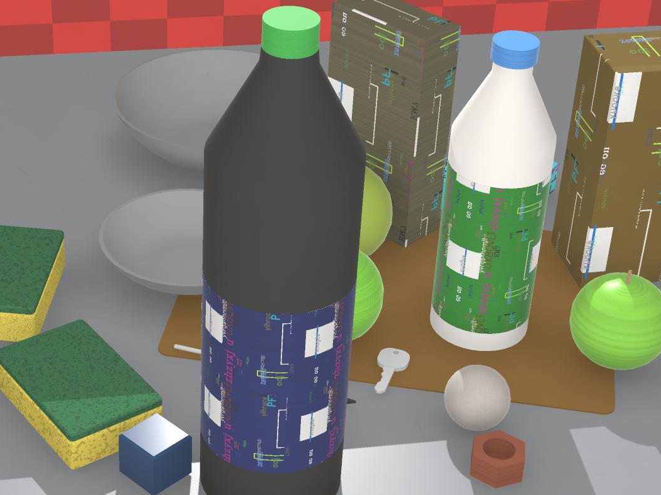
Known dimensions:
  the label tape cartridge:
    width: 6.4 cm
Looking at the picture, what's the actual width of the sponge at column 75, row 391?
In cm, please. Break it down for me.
Distance ≈ 99.8 cm
Edge pixels: (31, 424), (115, 351)
Apparent span = sqrt((115 - 31)^2 + (424 - 351)^2) = 111 px
Focal length ≈ 1540 px
True span = distance * apparent span / focal length = 99.8 * 111 / 1540 = 7.2 cm
